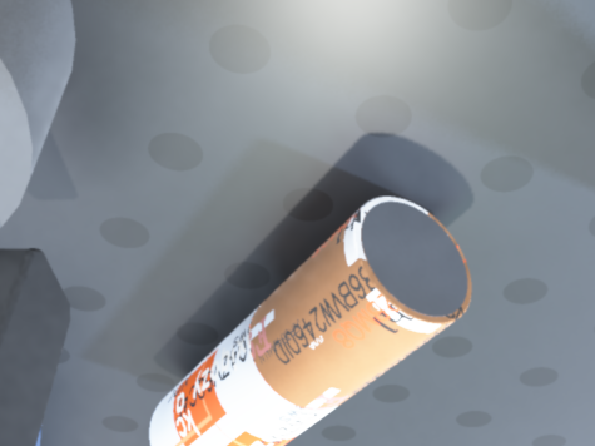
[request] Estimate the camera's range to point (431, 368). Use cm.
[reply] 15.9 centimetres
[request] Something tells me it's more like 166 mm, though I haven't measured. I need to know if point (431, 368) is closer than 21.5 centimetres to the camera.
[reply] yes
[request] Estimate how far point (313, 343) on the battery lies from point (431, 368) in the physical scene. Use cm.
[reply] 4.8 centimetres
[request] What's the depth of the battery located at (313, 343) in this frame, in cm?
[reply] 11.9 centimetres
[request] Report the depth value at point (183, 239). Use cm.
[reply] 13.2 centimetres
